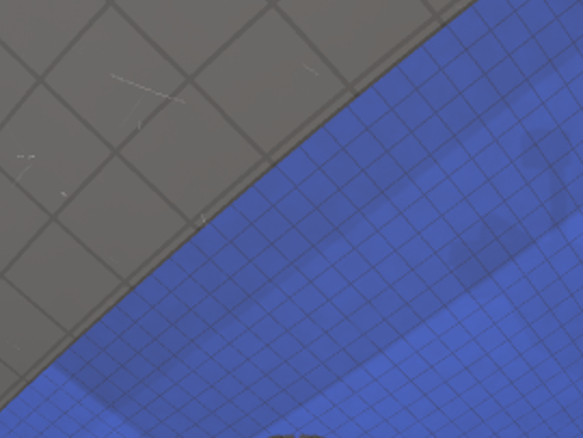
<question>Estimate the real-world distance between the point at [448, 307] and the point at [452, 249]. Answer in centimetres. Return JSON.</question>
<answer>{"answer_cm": 14.1}</answer>
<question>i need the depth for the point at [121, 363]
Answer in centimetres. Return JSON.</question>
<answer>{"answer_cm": 142.6}</answer>
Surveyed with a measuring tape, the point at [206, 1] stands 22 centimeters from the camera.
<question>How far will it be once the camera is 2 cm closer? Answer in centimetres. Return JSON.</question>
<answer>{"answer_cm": 20}</answer>
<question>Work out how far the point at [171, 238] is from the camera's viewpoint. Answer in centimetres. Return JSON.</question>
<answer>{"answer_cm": 25.9}</answer>
